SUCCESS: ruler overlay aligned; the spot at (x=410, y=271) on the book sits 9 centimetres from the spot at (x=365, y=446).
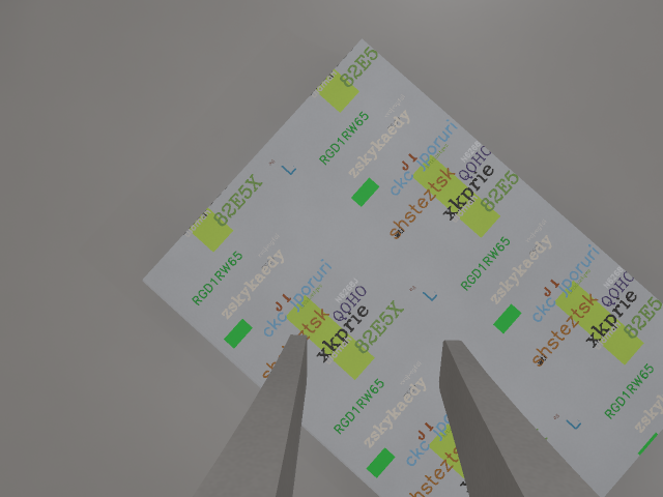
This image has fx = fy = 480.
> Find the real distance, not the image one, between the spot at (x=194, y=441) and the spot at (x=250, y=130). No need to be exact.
17 centimetres
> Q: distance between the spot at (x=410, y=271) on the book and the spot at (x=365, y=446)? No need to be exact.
9 centimetres
